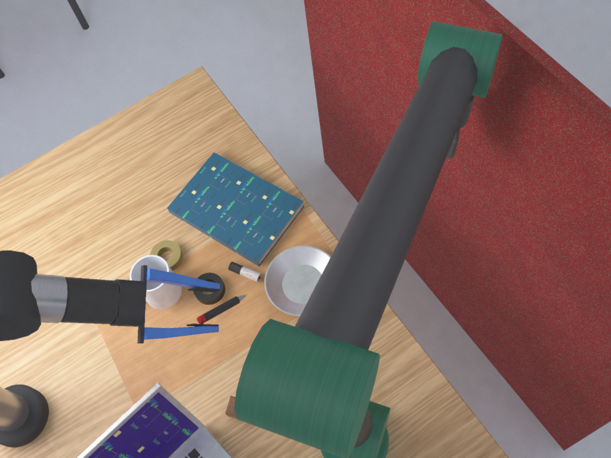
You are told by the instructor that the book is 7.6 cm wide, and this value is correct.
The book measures 7.6 cm across.
